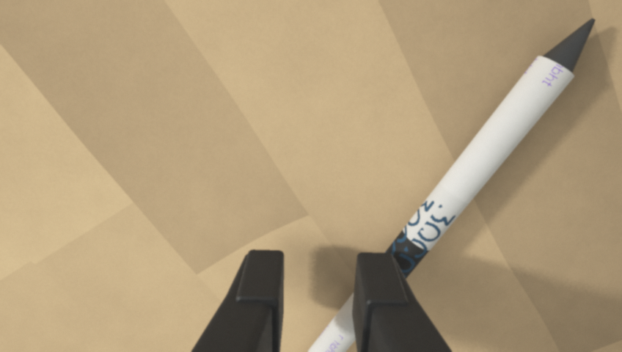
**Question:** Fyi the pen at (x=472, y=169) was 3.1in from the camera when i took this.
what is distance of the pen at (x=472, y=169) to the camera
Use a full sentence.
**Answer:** The camera sees the pen at (x=472, y=169) at a depth of 3.1in.

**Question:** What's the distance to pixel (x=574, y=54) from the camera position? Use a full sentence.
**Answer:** The depth of pixel (x=574, y=54) is 2.8in.

